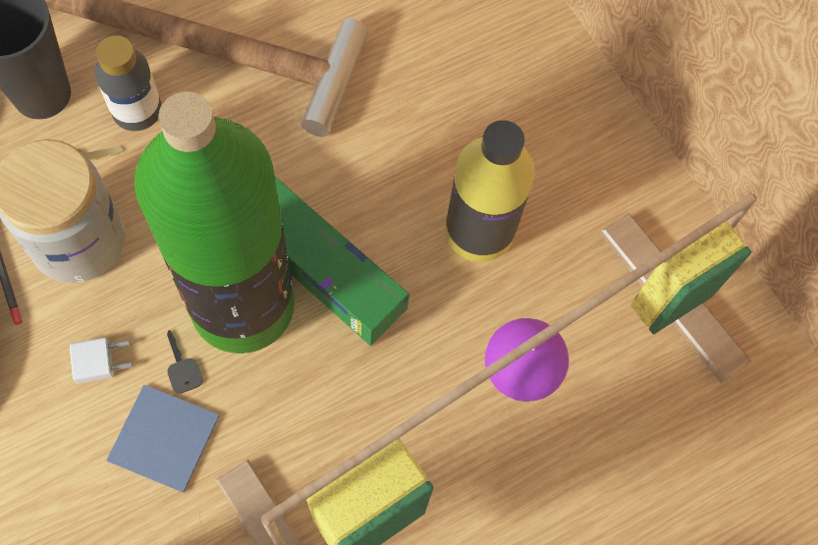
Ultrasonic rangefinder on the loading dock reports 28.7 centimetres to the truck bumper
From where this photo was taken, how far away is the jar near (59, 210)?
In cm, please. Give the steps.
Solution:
True size ≈ 7.7 cm
Edges: (13, 234), (105, 188)
Size in pixels = √((105 − 13)² + (234 − 188)²) = 103 px
Focal length ≈ 1060 px
Distance from the camera = focal length × true size / size in pixels = 1060 × 7.7 / 103 = 79.2 cm
